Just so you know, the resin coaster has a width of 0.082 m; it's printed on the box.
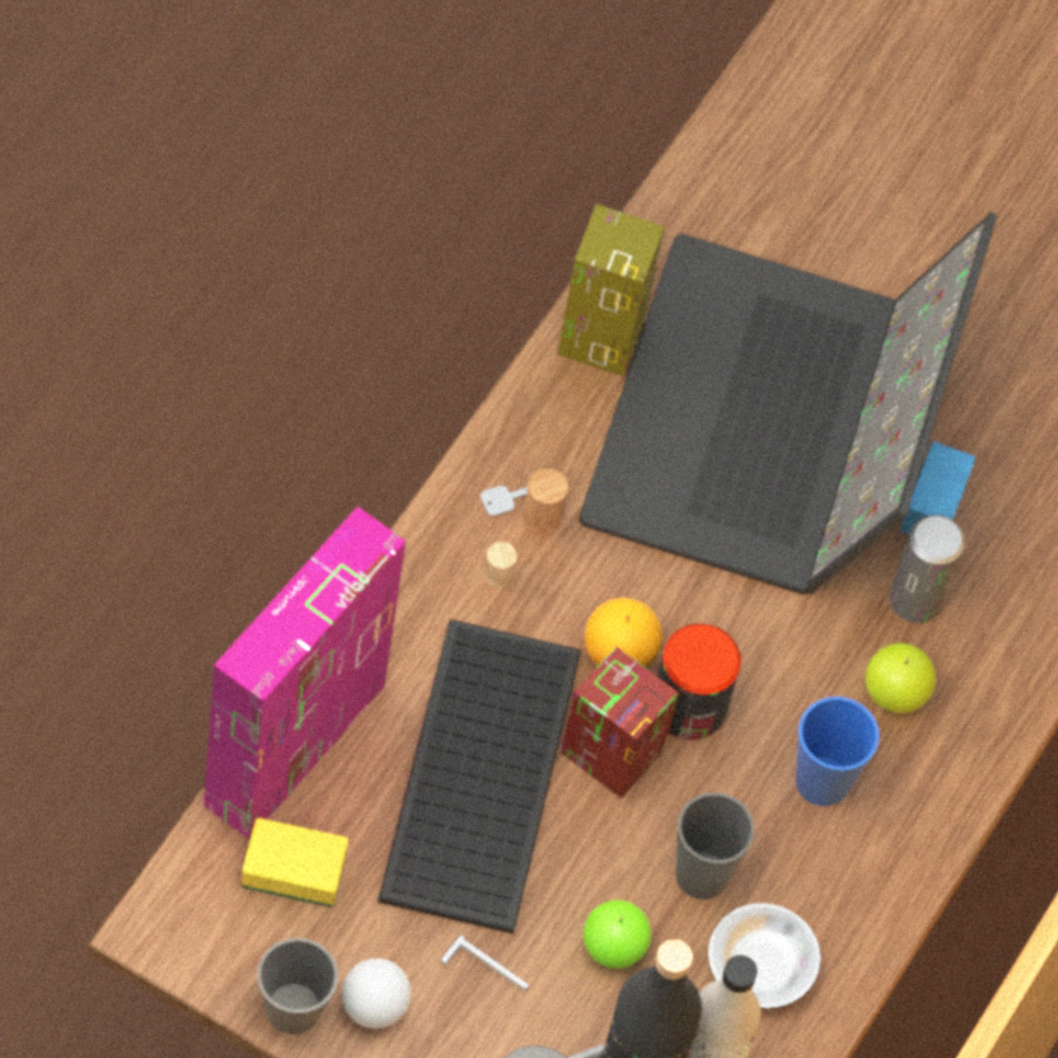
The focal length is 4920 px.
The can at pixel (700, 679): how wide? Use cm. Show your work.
Depth ≈ 460.7 cm
Edge pixels: (659, 671), (732, 692)
Span in the image = √((732 − 659)² + (692 − 671)²) = 76 px
Physical span = depth × span in the image ÷ focal length = 460.7 × 76 ÷ 4920 = 7.1 cm
